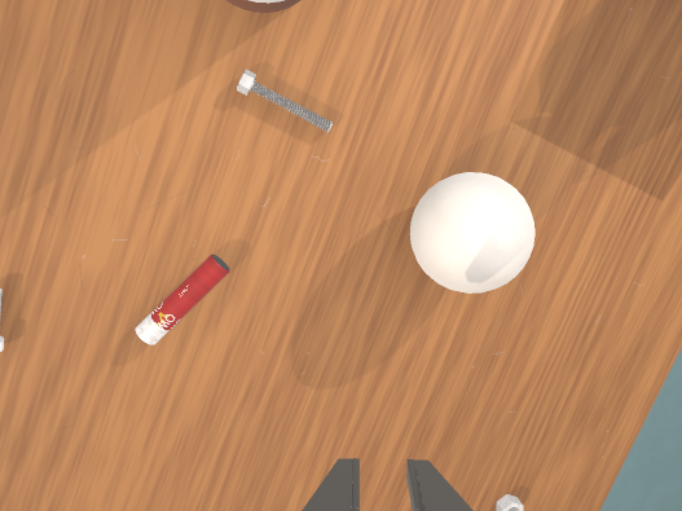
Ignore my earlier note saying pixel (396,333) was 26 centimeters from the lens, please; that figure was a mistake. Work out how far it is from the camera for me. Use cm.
22.8
